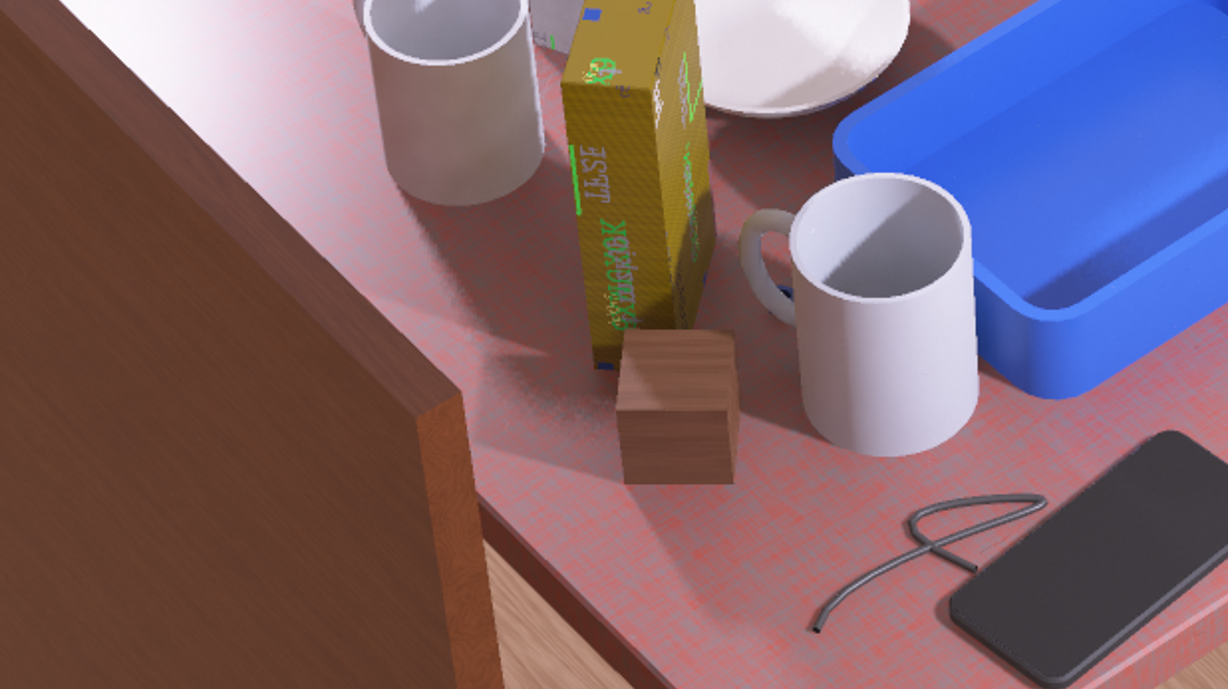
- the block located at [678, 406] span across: 5 cm
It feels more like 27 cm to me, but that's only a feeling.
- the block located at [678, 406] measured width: 5 cm
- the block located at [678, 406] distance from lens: 253 cm
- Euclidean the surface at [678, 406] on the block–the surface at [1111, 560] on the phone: 20 cm
